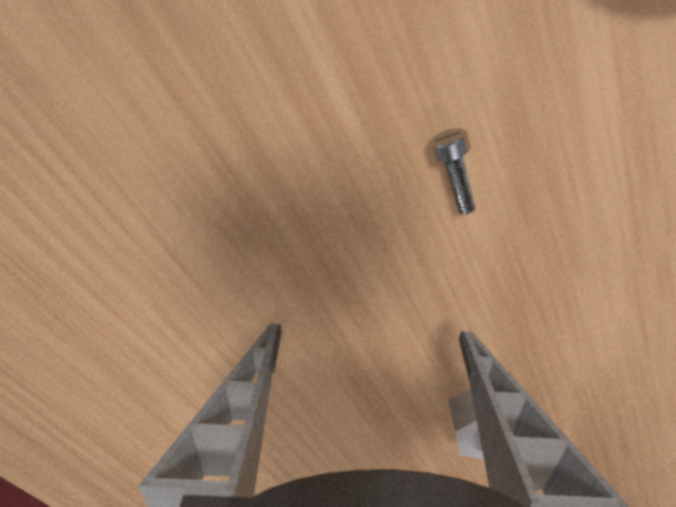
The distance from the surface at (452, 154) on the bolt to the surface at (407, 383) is 116 mm.
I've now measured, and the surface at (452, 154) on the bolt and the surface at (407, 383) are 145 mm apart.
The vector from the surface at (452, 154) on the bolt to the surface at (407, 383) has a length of 145 mm.
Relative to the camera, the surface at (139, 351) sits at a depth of 249 mm.
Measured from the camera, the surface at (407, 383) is 257 mm away.
